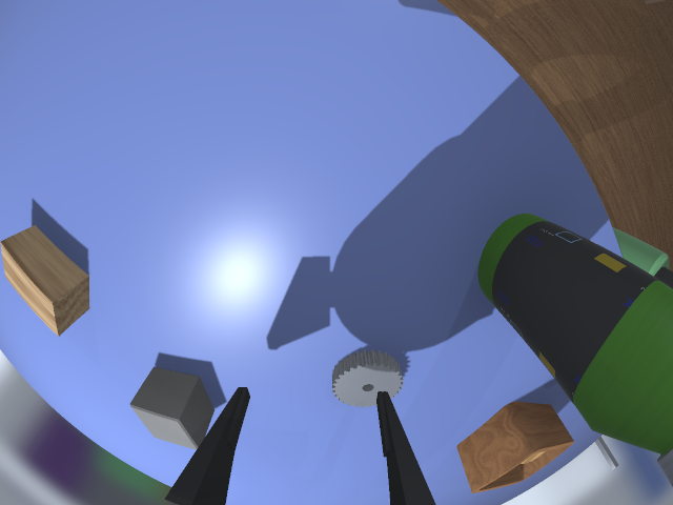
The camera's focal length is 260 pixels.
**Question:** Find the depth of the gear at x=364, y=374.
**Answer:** It's 13.2 cm away.

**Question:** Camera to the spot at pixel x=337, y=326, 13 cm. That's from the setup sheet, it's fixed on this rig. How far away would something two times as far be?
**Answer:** It works out to 26 cm.

